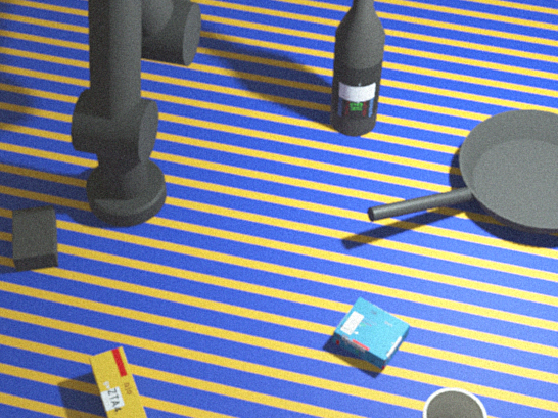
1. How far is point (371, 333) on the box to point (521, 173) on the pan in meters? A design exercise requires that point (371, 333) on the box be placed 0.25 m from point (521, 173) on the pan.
0.4 m
